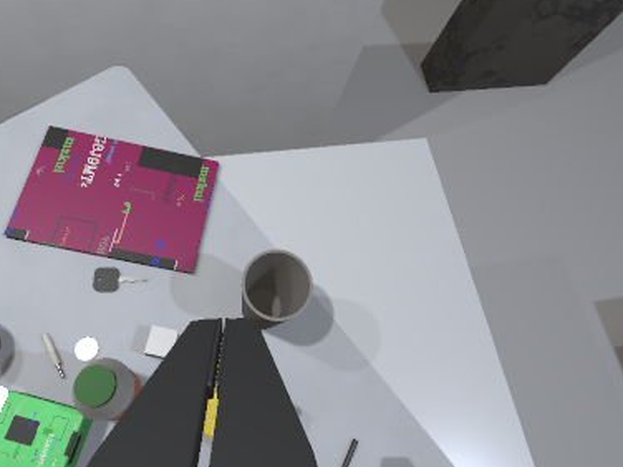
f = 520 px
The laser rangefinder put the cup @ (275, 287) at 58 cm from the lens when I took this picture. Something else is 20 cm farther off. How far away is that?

78 cm

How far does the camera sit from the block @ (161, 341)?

approximately 53.2 cm

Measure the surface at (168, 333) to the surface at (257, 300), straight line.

approximately 10.5 cm

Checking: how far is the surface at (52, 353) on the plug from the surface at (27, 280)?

approximately 8.5 cm

